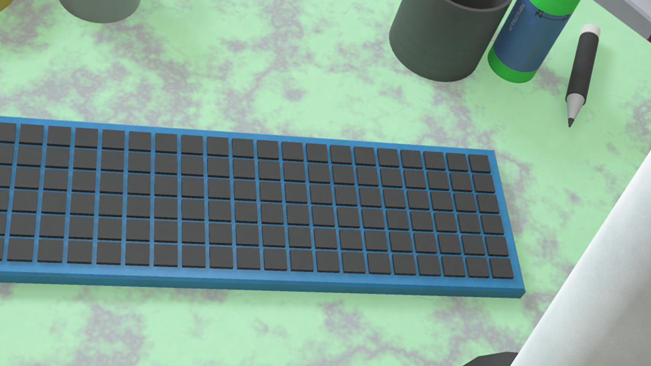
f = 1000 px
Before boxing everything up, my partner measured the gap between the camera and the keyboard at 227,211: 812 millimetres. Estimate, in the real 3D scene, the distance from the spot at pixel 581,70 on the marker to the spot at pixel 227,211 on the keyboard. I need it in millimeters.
410 millimetres
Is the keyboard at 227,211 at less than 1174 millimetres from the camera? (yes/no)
yes
